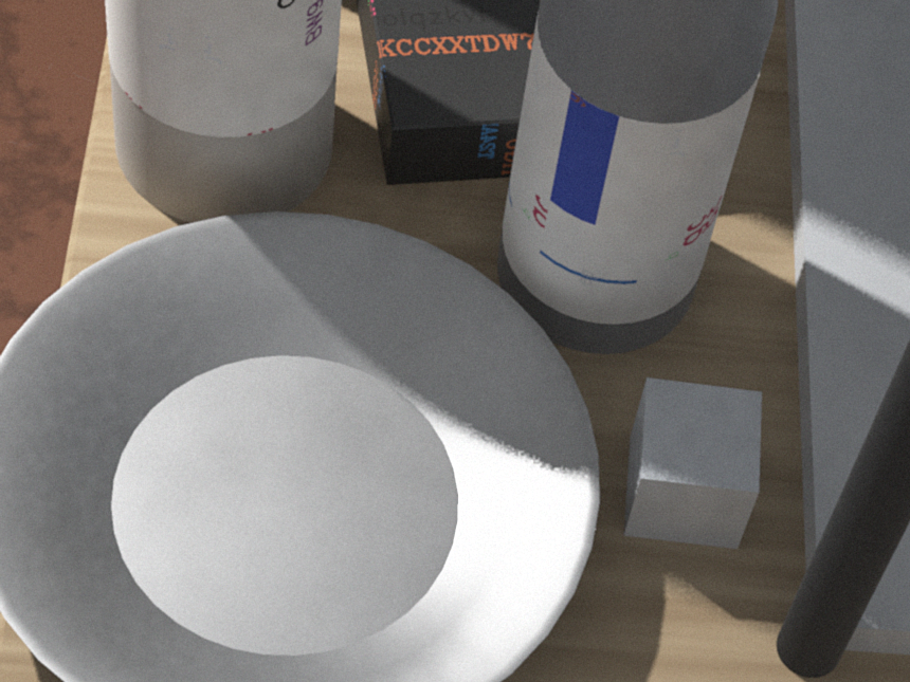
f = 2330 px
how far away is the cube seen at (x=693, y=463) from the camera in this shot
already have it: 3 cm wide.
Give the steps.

Physical span = 3.0 cm (as stated)
Opposite edges: (629, 455), (759, 471)
Apparent span = √((759 - 629)² + (471 - 455)²) = 131 px
Depth = focal length × physical span / apparent span = 2330 × 3.0 / 131 = 53.4 cm
